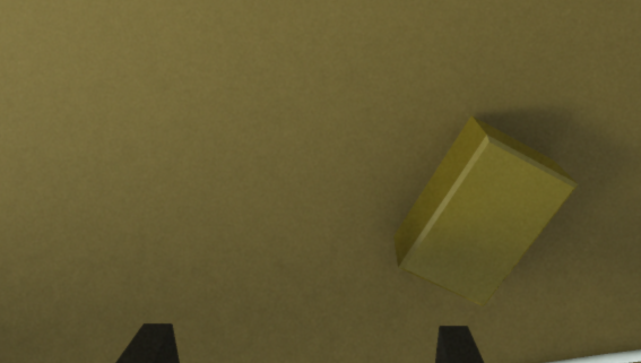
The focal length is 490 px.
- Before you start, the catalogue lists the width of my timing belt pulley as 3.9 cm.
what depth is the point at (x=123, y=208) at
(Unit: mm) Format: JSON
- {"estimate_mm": 164}
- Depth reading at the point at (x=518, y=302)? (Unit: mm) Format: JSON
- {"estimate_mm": 170}
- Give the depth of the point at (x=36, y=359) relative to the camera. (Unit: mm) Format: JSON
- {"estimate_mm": 192}
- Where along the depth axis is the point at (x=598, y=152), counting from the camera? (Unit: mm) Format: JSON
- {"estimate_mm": 145}
